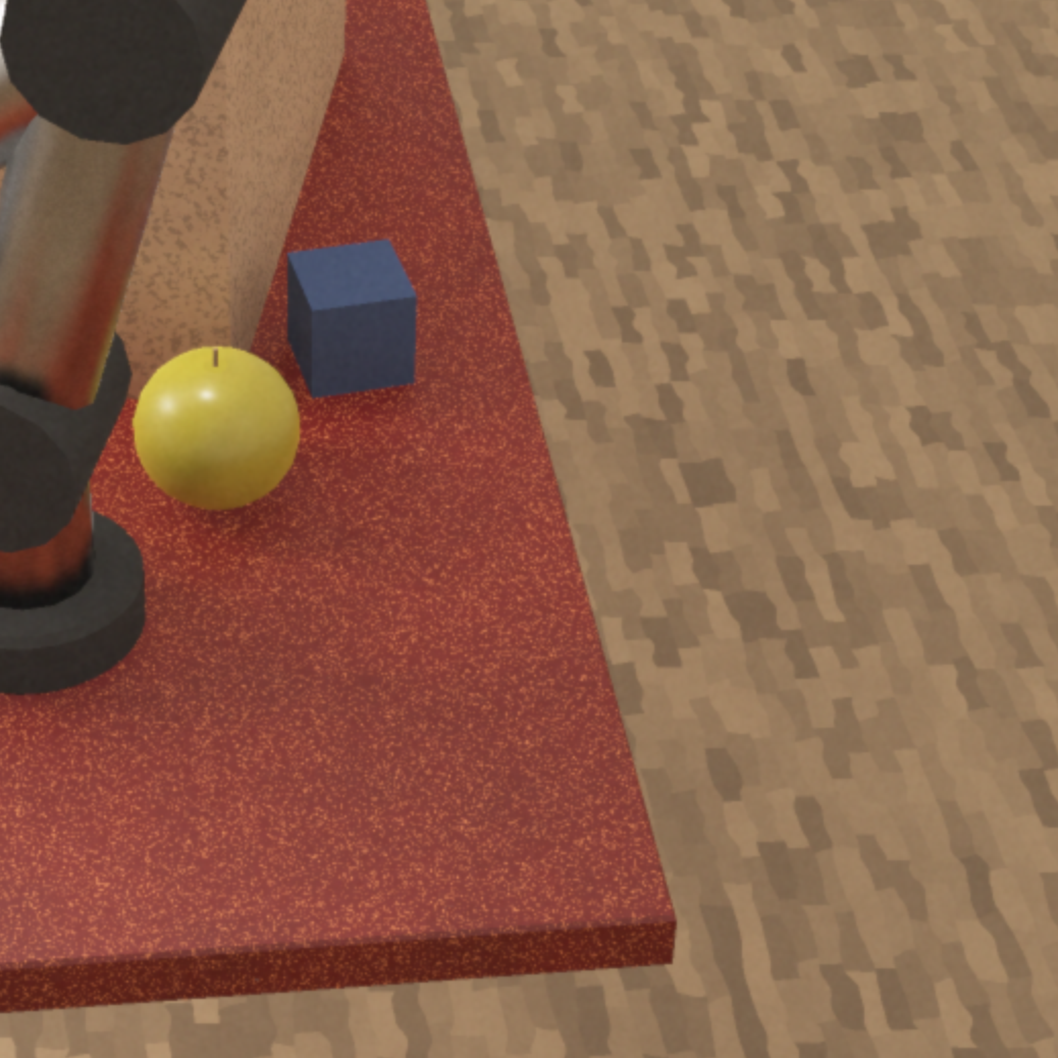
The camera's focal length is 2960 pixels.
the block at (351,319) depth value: 1.52 m.
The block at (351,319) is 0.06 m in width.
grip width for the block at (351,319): 0.06 m.
